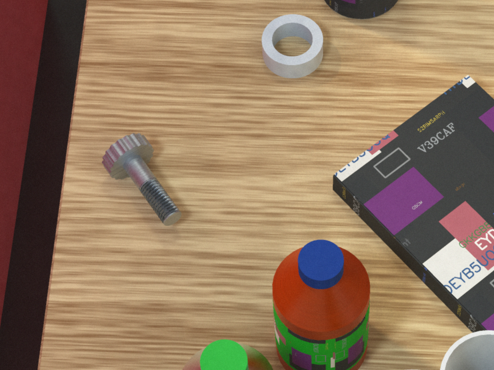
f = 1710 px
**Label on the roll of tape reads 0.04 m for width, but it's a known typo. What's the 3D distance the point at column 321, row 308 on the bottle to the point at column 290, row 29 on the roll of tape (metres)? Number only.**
0.31

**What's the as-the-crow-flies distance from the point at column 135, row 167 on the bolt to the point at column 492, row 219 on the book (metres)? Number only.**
0.27

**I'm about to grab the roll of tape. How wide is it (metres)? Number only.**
0.05

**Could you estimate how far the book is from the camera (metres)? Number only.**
1.25

